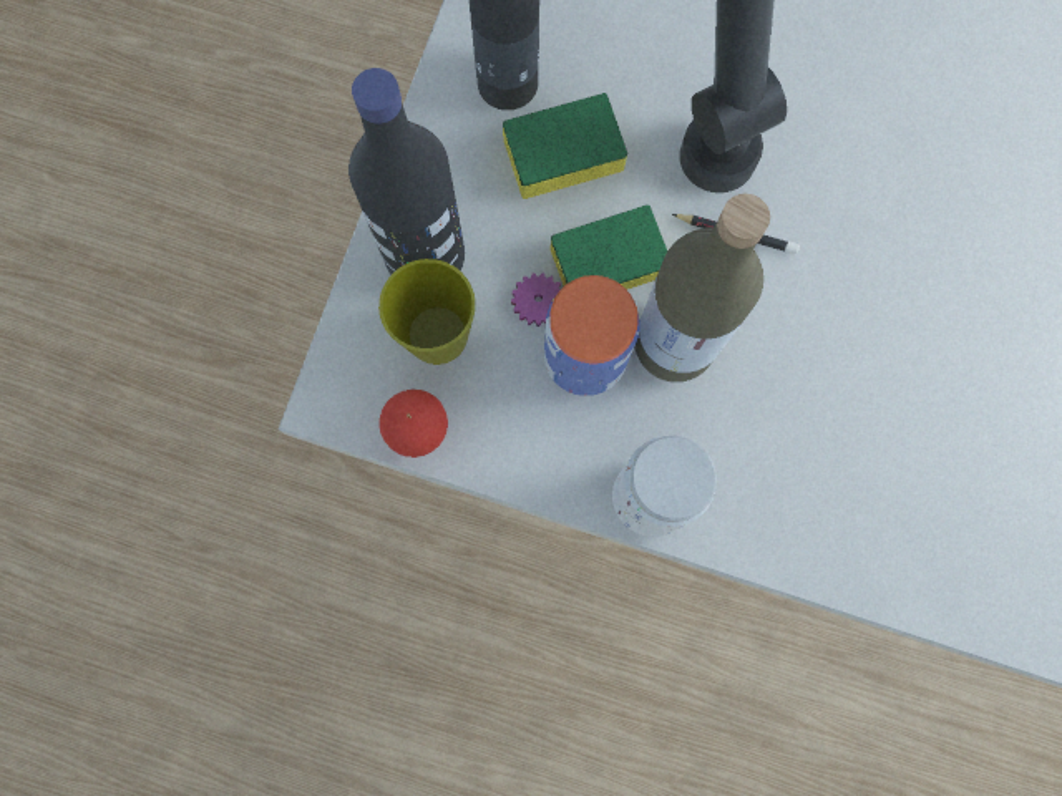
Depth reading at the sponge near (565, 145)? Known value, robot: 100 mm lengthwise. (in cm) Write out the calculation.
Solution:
True span = 10.0 cm (your figure)
Opposite edges: (511, 160), (619, 130)
Span in the image = √((619 − 511)² + (160 − 130)²) = 112 px
Focal length ≈ 970 px
Distance from the camera = focal length × true span / span in the image = 970 × 10.0 / 112 = 86.6 cm
